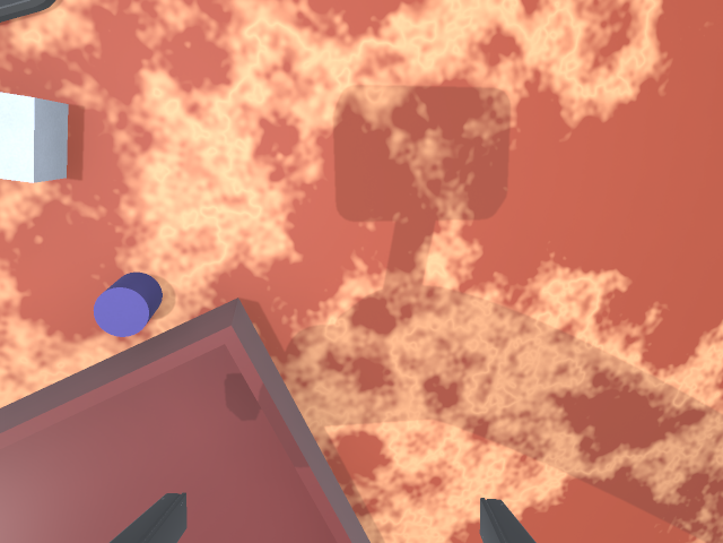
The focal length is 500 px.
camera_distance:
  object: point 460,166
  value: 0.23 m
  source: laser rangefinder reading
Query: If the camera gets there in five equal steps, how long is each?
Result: It works out to 0.046 m.
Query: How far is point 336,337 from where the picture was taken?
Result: It's 0.24 m away.
